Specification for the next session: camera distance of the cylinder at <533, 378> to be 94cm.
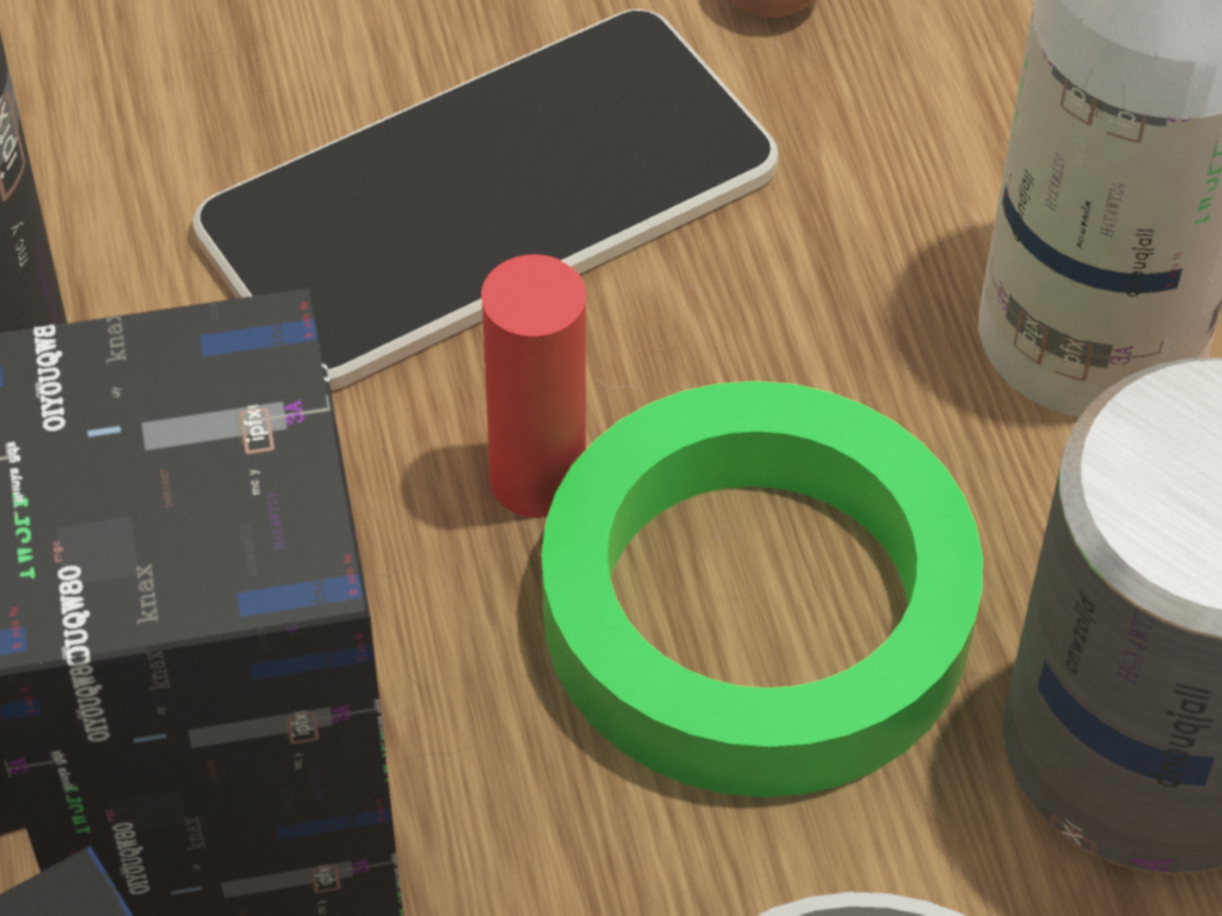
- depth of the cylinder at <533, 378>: 68.8cm
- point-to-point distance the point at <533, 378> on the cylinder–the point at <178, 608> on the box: 22.6cm
